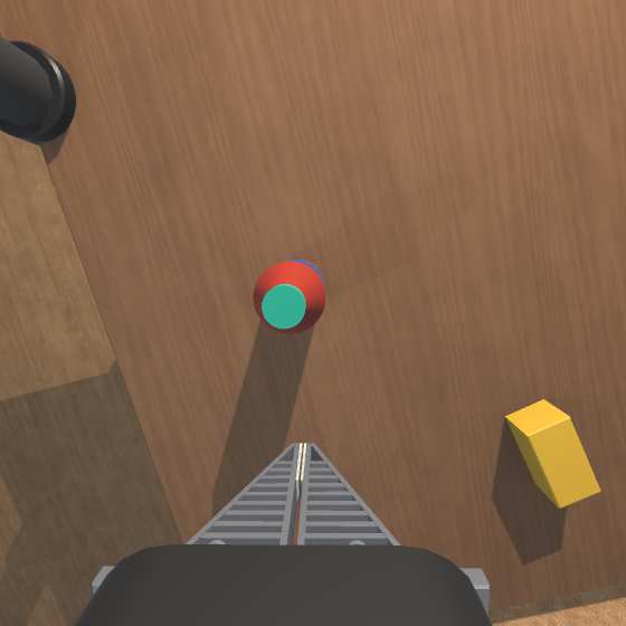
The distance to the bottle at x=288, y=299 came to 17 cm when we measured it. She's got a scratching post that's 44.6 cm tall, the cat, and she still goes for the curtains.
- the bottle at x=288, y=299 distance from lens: 17 cm
